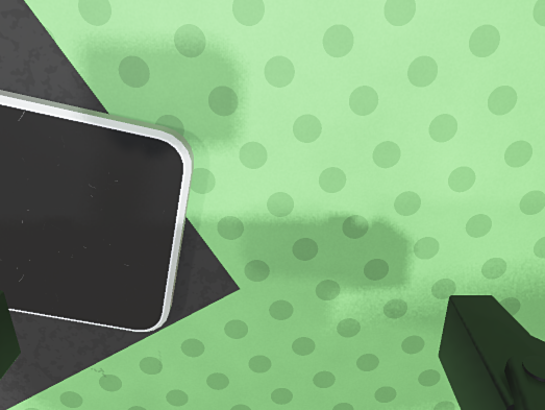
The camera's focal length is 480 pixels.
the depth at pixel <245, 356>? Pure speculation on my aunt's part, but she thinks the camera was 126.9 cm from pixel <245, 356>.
Pixel <245, 356> is at a depth of 17.8 cm.
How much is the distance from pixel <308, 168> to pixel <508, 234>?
The direct distance between pixel <308, 168> and pixel <508, 234> works out to 7.1 cm.
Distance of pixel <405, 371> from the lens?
Seen from the camera, pixel <405, 371> lies at a depth of 18 cm.
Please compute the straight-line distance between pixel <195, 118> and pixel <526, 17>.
Taking depth into account, pixel <195, 118> and pixel <526, 17> are 9.7 cm apart.
